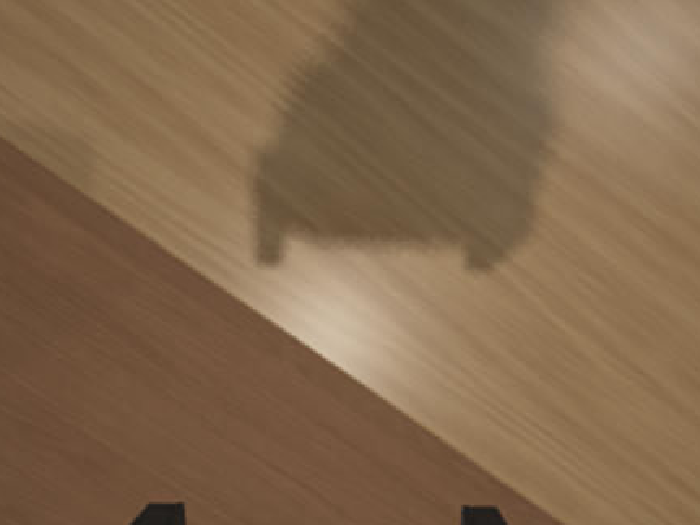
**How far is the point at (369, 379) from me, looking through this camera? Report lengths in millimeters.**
260

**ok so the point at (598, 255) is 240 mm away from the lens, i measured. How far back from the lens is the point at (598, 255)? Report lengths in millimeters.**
240

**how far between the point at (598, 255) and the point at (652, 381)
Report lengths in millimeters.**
63

